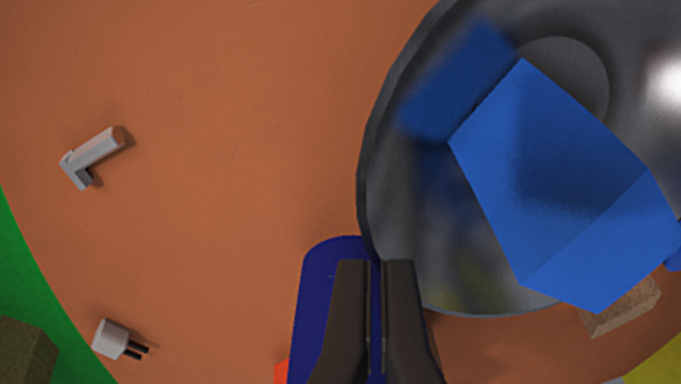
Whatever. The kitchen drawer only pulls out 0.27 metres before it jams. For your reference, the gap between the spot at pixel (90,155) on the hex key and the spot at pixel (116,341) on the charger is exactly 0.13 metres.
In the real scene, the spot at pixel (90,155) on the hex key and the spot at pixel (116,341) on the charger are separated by 0.13 metres, point to point.
